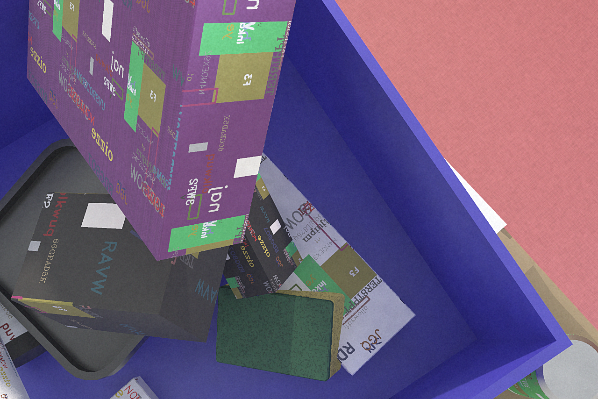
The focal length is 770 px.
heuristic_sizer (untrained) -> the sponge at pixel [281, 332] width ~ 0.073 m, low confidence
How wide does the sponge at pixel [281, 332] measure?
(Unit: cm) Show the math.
Depth ≈ 62.4 cm
Endpoints: (275, 372), (282, 289)
Size in the image = sqrt((282 - 275)^2 + (372 - 289)^2) = 83 px
Actual size = depth * size in the image / focal length = 62.4 * 83 / 770 = 6.7 cm
